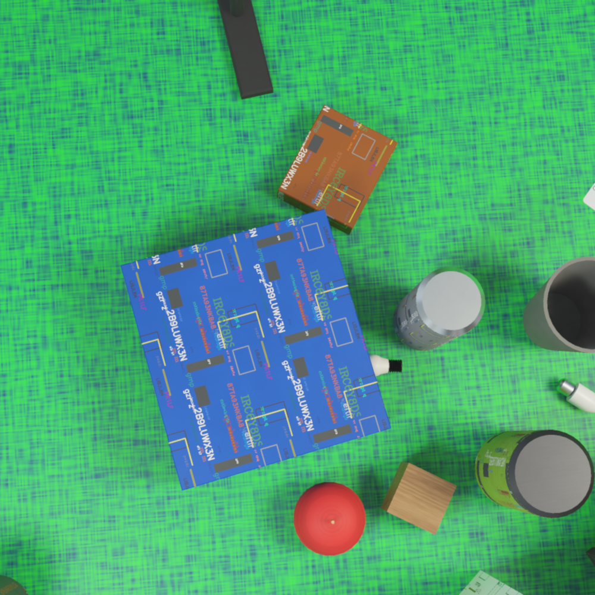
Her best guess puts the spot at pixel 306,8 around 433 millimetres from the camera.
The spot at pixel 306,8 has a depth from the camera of 905 millimetres.
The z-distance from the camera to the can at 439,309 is 733 millimetres.
